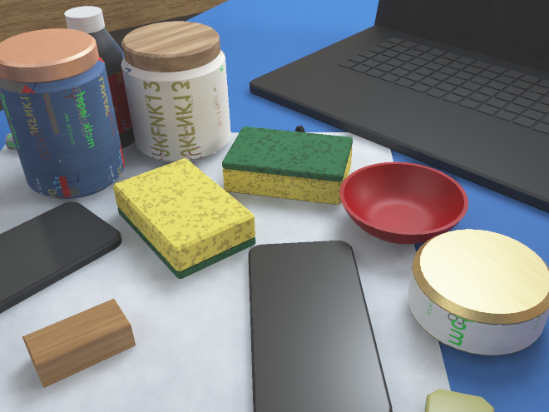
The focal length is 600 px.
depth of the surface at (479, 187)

Around 49.8 cm.

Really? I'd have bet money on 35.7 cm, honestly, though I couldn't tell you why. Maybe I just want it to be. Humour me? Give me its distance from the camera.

That's 49.8 cm.

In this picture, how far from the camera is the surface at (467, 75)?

Close to 64.9 cm.

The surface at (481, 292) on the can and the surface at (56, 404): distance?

It comes to 24.8 cm.

